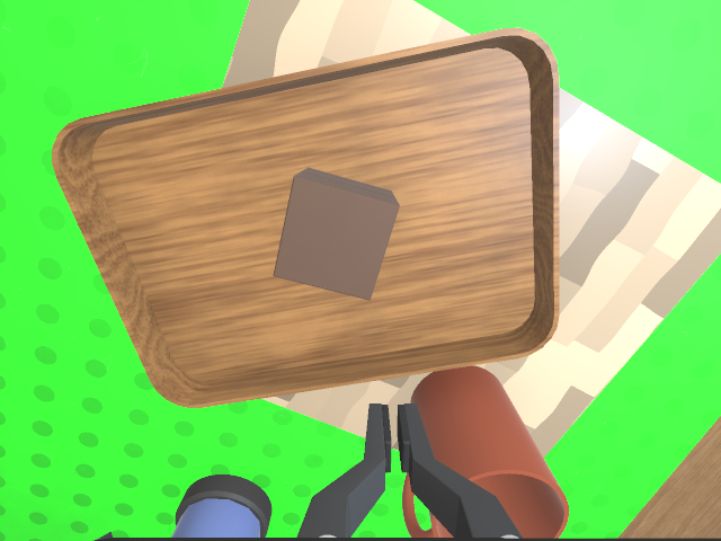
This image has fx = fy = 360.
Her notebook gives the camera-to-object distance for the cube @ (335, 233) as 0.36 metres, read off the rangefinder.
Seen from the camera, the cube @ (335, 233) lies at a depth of 0.36 metres.
